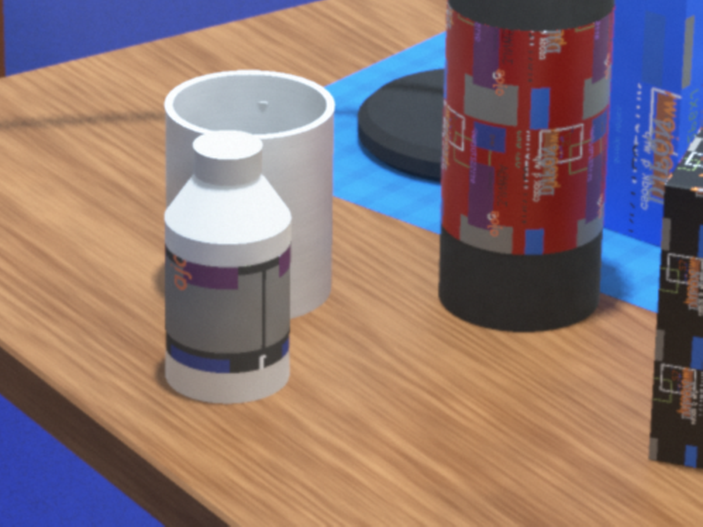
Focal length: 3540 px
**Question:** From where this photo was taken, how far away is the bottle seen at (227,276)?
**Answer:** 1.54 m

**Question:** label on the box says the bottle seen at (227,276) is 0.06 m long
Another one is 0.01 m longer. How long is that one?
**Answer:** 0.07 m

